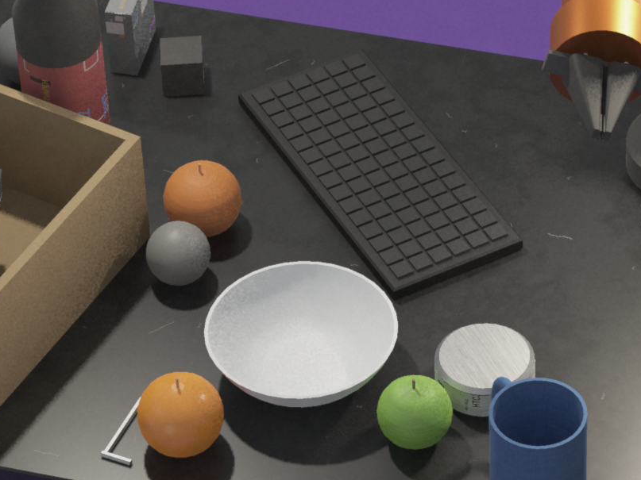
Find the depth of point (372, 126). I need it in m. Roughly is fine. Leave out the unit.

3.3

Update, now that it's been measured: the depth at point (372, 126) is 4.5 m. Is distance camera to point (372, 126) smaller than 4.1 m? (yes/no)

no

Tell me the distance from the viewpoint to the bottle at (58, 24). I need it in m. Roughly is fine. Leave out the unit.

4.3

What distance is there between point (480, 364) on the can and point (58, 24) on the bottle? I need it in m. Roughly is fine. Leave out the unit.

0.6

